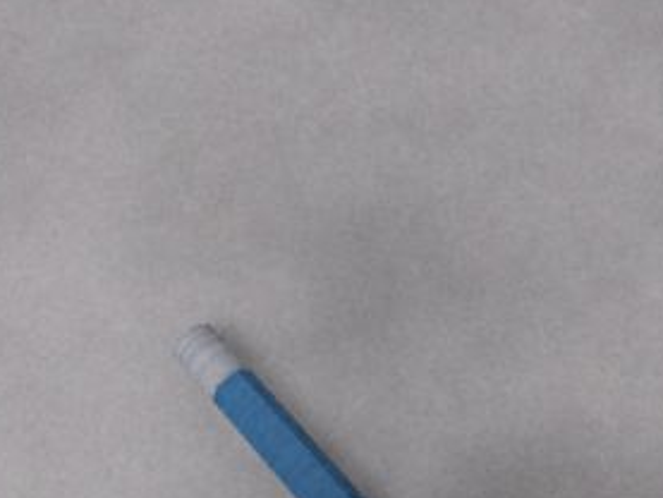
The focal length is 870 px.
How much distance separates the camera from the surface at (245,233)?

210 mm

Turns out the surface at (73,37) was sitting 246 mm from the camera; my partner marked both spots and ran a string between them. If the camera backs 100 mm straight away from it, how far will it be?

346 mm

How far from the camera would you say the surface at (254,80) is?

233 mm

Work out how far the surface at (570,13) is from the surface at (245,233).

105 mm

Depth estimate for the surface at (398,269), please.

202 mm

